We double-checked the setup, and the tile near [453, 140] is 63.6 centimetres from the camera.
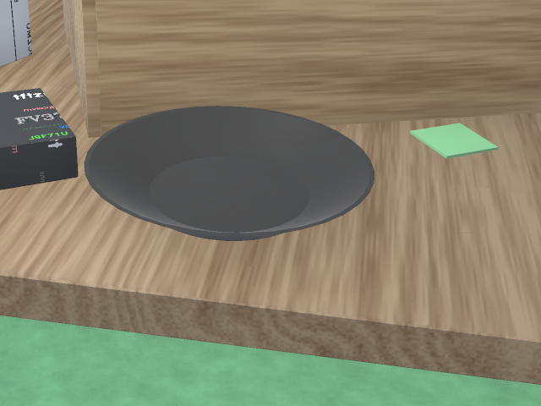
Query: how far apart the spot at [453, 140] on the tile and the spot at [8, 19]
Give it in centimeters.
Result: 37.3
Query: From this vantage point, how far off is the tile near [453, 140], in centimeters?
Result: 63.6
